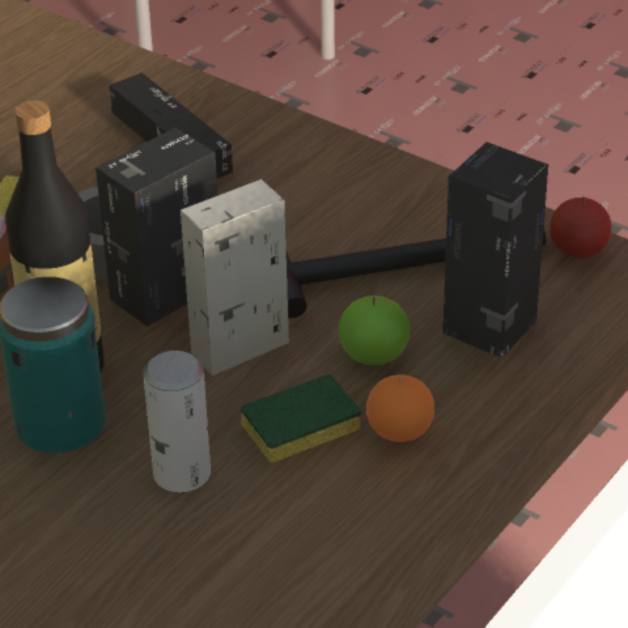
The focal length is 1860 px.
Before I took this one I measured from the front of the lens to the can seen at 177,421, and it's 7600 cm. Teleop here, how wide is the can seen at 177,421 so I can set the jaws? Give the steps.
7600 cm can't be right, so I'll go by the picture.
Distance: about 166.4 cm
Endpoints: (148, 424), (206, 419)
Span in pixels = sqrt((206 - 148)^2 + (424 - 419)^2) = 58 px
Real span = distance * span in pixels / focal length = 166.4 * 58 / 1860 = 5.2 cm
